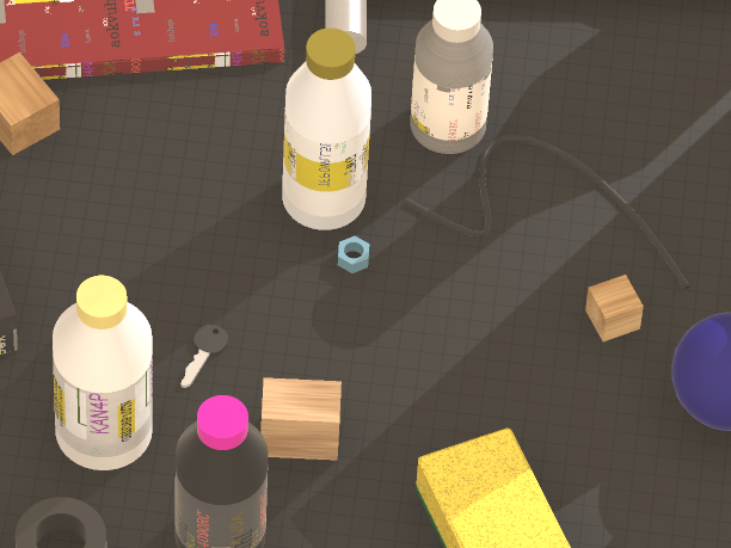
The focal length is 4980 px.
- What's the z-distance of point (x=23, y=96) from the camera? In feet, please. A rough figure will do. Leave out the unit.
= 10
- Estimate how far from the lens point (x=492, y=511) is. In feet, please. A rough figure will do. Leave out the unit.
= 10
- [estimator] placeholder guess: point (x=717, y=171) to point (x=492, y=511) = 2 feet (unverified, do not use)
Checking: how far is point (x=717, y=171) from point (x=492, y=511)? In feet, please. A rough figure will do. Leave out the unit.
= 1
